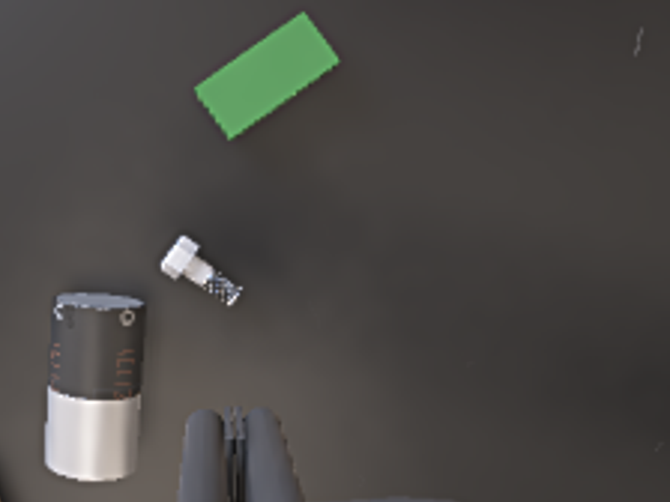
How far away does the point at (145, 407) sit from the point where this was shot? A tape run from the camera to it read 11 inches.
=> 11 inches
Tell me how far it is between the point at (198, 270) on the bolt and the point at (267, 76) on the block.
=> About 3 inches
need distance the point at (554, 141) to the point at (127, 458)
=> About 8.2 inches
